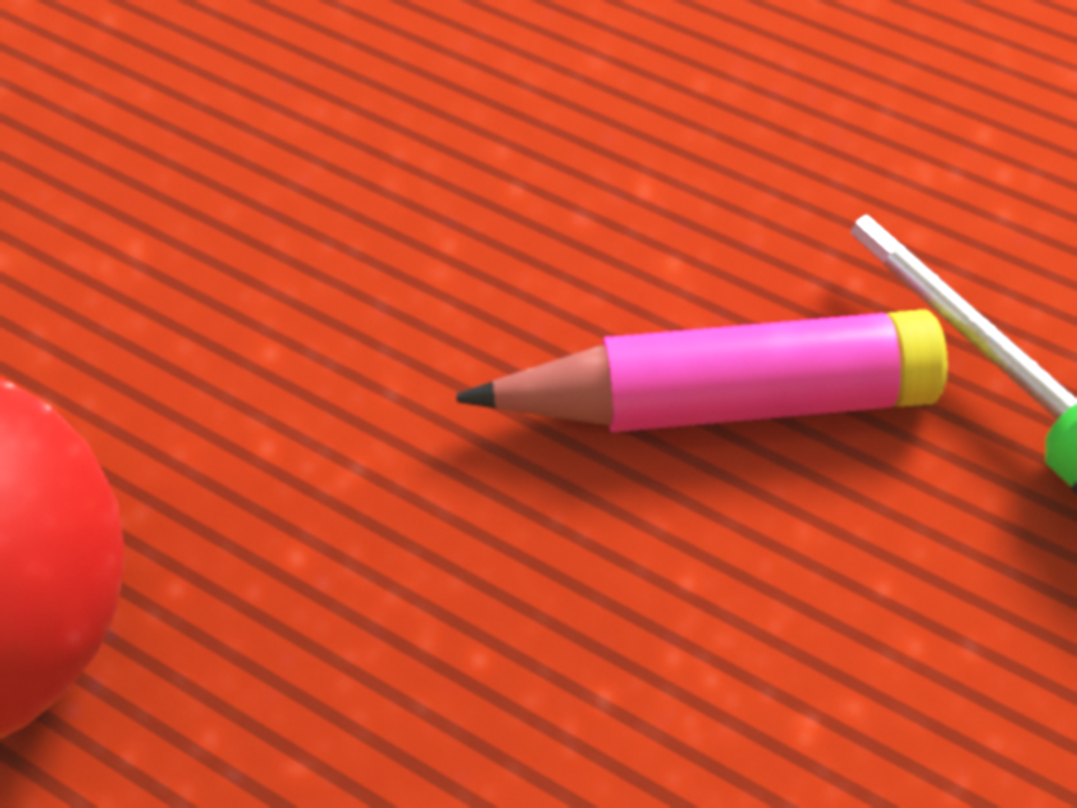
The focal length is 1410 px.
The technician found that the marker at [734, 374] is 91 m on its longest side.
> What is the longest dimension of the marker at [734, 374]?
About 91 mm, going by the photo. Is 91 m a typo?
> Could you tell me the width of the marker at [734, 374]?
Maybe 17 mm.
